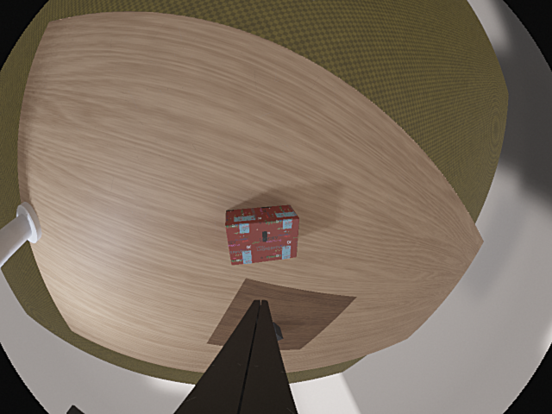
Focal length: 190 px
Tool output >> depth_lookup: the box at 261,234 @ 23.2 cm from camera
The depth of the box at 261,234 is 23.2 cm.
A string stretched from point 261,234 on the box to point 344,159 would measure 15.9 cm.
